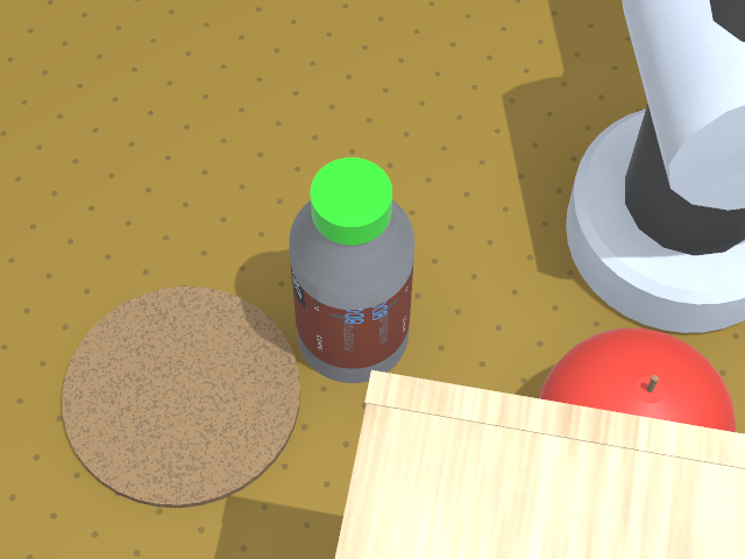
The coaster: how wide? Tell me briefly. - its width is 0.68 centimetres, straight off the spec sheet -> Roughly 10 centimetres. The 0.68 centimetres figure must have the wrong number or unit.
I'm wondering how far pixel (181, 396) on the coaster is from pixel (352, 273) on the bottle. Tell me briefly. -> It comes to 11.3 centimetres.
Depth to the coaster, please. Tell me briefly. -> 60.2 centimetres, roughly.
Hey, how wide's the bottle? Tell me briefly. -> Looks like 4.7 centimetres.
